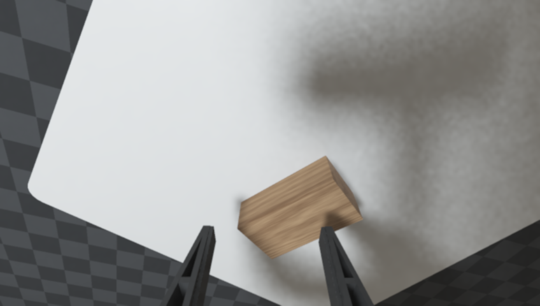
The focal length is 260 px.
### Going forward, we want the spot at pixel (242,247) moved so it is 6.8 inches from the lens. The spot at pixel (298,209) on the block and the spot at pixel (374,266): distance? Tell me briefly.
~4.6 inches

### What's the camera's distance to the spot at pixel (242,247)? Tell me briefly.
8 inches from the camera.

